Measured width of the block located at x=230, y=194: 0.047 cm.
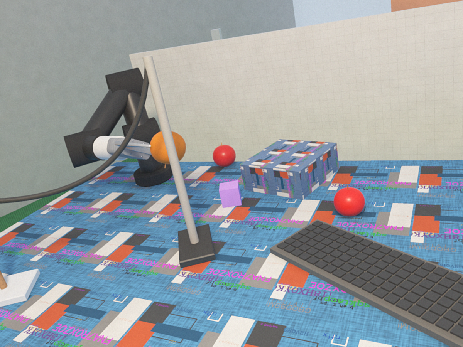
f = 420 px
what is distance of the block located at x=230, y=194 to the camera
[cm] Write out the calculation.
0.047 cm can't be right, so I'll go by the picture.
Actual size ≈ 4.7 cm
Edge pixels: (220, 196), (240, 192)
Size in pixels = √((240 − 220)² + (196 − 192)²) = 20 px
Depth = focal length × actual size ÷ size in pixels = 420 × 4.7 ÷ 20 = 98.7 cm
